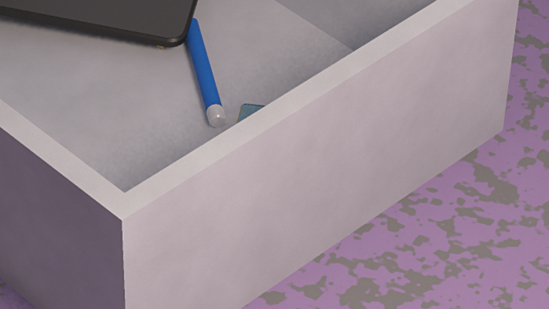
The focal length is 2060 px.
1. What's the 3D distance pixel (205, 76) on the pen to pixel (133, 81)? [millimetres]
46
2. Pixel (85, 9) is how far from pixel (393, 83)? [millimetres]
249
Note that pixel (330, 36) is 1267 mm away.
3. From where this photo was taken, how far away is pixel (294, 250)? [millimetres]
1107
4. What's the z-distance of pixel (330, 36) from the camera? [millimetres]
1267
